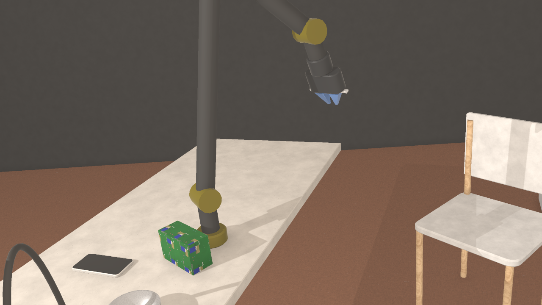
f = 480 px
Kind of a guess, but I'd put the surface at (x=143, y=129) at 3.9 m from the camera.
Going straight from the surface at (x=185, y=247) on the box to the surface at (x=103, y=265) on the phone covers 0.239 m.
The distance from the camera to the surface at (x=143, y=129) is 4.305 m.
